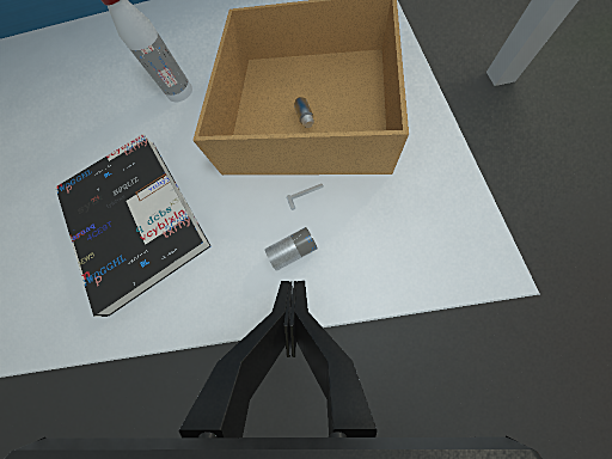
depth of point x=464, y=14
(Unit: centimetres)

Around 137.2 centimeters

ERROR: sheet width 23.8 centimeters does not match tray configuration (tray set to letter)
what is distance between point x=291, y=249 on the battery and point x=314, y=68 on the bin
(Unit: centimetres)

Around 35 centimeters

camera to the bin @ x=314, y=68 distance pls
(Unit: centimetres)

Around 42.5 centimeters

